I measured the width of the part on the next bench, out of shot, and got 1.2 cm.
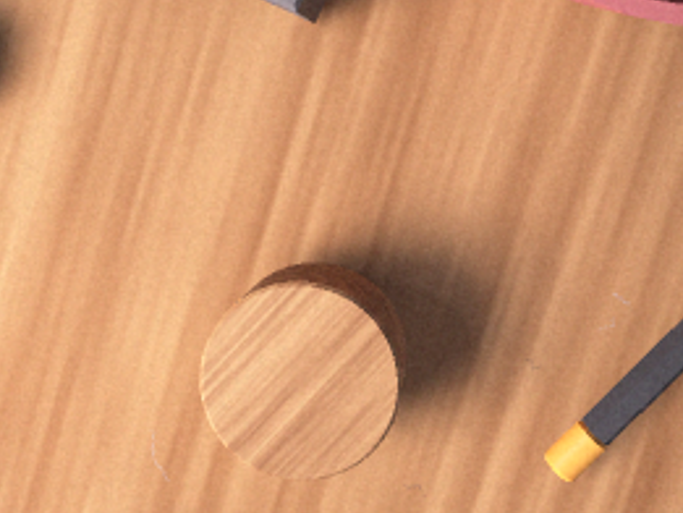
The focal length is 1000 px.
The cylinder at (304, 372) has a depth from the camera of 20.8 cm.
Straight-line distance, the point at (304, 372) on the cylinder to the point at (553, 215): 6.7 cm.
